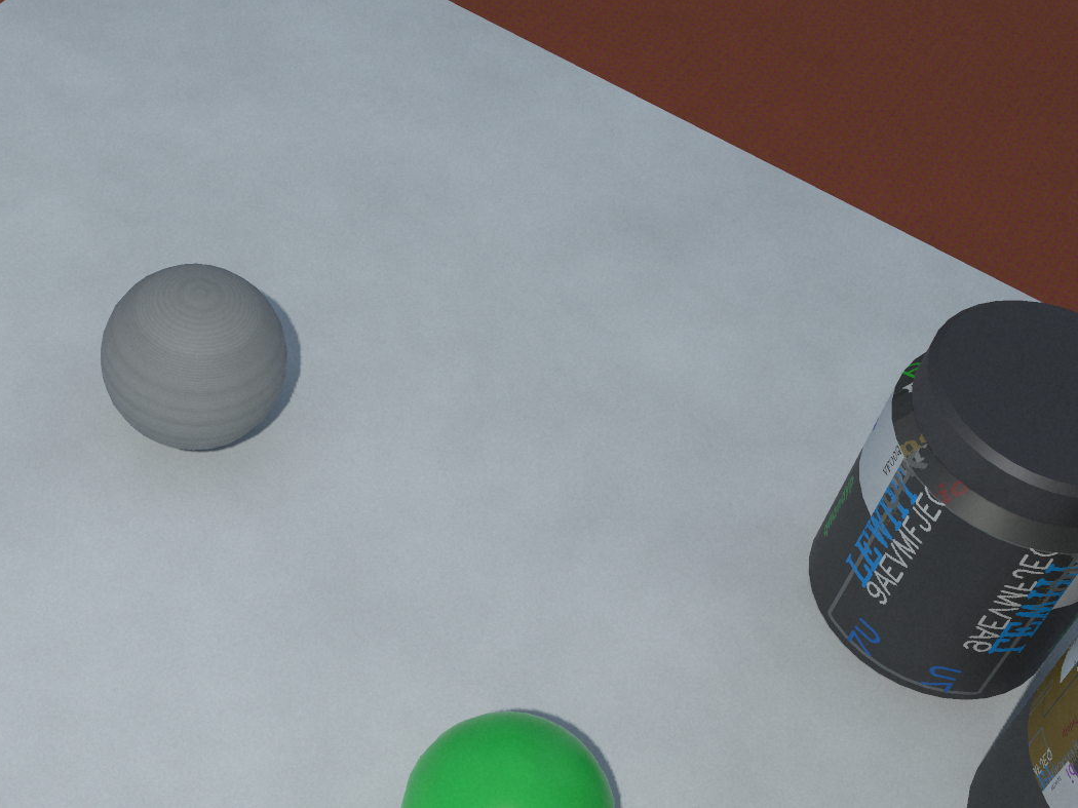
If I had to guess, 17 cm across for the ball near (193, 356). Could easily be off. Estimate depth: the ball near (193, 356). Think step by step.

Physical span ≈ 5.1 cm
Endpoints: (101, 356), (286, 356)
Span in the image = 286 − 101 = 185 px
Focal length ≈ 1850 px
Depth = focal length × physical span ÷ span in the image = 1850 × 5.1 ÷ 185 = 51.0 cm
